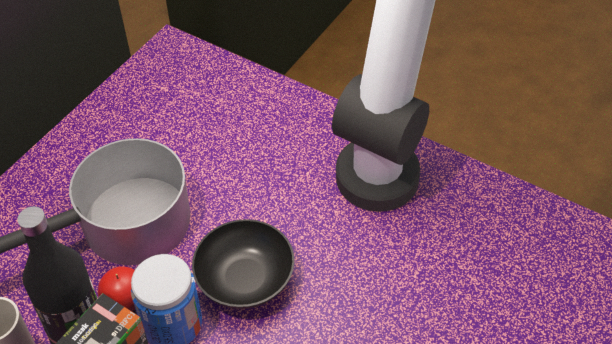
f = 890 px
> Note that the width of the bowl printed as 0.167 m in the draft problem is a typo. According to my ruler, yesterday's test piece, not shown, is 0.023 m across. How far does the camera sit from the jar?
1.14 m
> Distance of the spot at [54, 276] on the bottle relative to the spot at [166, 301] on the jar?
0.154 m
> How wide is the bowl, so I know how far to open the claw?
0.14 m
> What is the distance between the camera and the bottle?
1.061 m
